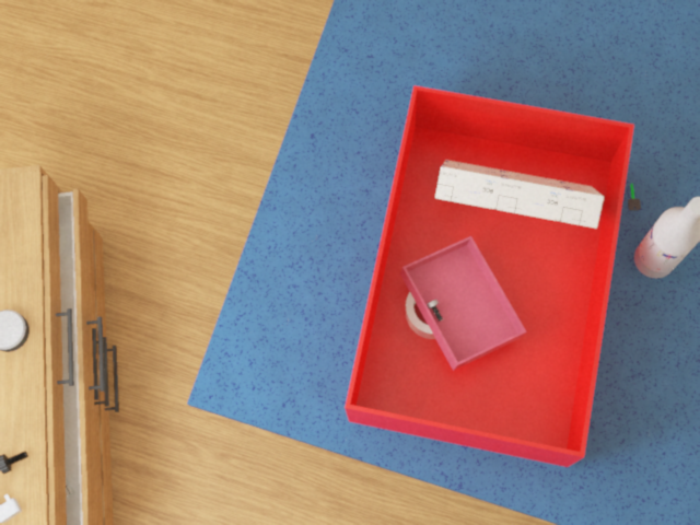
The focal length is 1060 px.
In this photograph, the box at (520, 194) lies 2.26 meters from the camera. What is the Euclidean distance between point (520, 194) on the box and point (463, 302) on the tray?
0.29 meters

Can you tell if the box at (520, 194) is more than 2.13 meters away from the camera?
Yes

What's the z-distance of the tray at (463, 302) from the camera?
2.39 meters

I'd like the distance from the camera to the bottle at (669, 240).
2.23 meters

